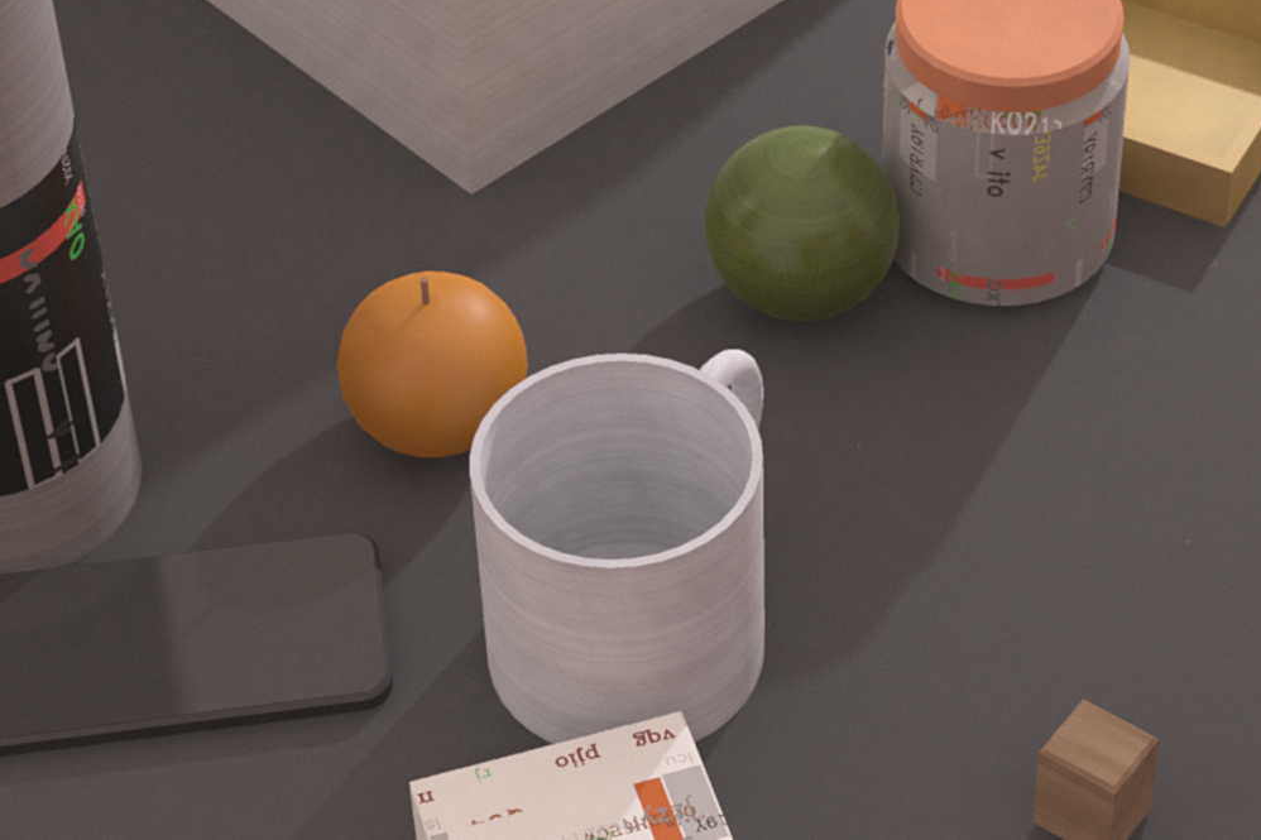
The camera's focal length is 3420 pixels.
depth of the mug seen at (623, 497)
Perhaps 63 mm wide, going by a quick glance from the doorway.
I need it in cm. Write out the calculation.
Actual size: about 8.4 cm
Opposite edges: (477, 548), (761, 545)
Size in pixels = sqrt((761 - 477)^2 + (548 - 545)^2) = 284 px
Distance = focal length * actual size / size in pixels = 3420 * 8.4 / 284 = 101.2 cm
